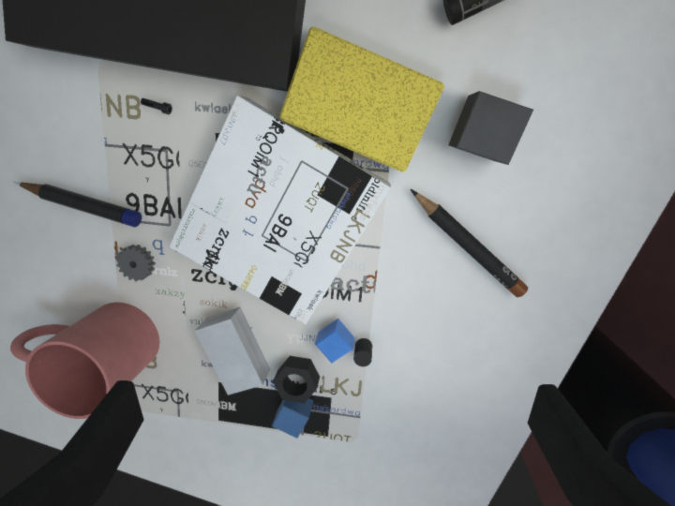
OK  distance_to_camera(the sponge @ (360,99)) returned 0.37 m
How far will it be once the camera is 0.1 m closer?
0.27 m.
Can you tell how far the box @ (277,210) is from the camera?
0.41 m.
